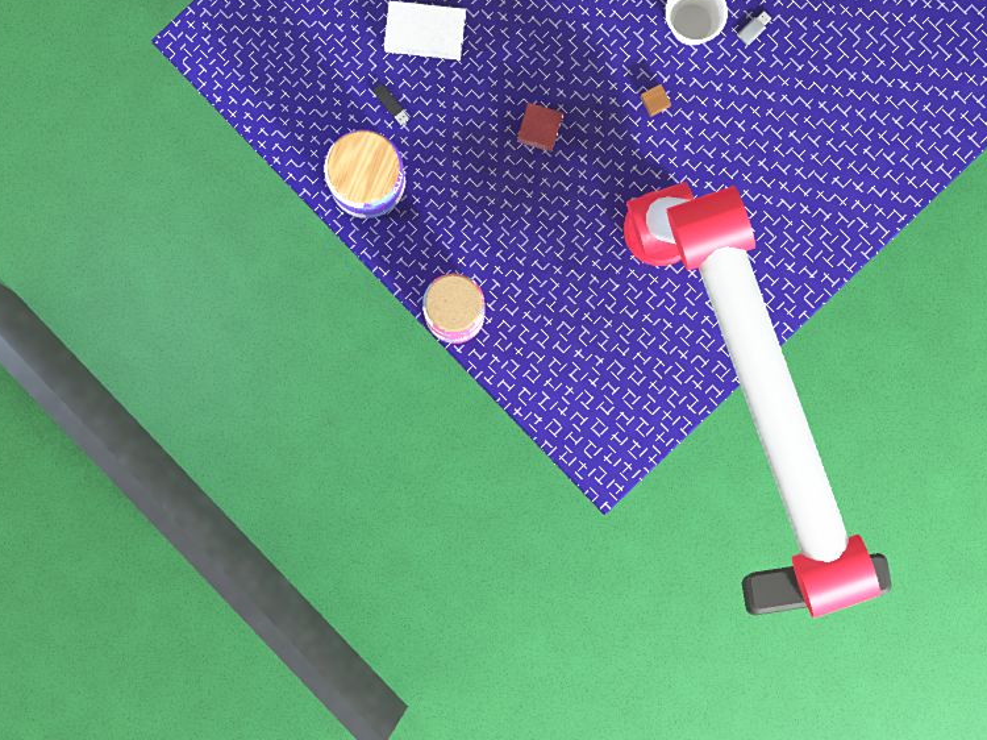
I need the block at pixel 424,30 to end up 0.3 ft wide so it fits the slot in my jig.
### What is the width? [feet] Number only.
0.2

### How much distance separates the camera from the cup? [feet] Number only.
12.5

